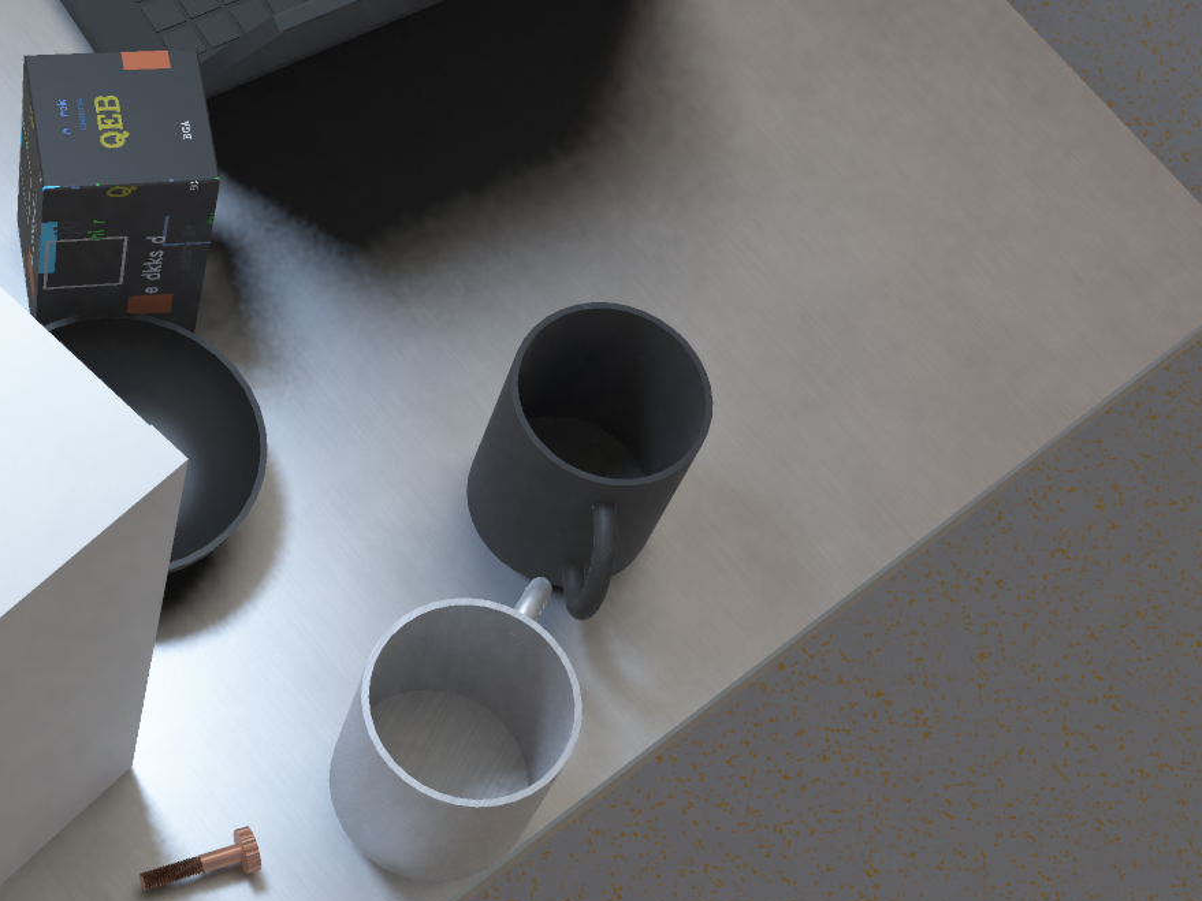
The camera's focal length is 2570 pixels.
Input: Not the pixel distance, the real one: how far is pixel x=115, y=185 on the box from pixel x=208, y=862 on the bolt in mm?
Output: 282
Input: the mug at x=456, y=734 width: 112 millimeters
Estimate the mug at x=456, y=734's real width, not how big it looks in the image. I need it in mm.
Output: 112
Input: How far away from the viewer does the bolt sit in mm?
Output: 1064
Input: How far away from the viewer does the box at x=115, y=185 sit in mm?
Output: 1050
